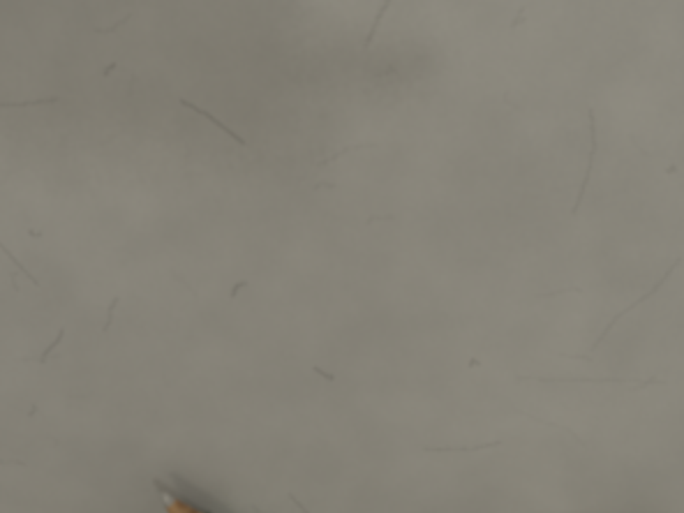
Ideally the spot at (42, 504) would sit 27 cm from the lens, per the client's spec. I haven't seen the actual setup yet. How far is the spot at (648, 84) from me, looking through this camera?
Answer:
It's roughly 23.2 cm from the lens.
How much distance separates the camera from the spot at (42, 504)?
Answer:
Its depth is about 31.4 cm.
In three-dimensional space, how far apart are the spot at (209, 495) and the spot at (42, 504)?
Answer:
Approximately 4.3 cm.
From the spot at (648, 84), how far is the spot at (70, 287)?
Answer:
Approximately 13.1 cm.
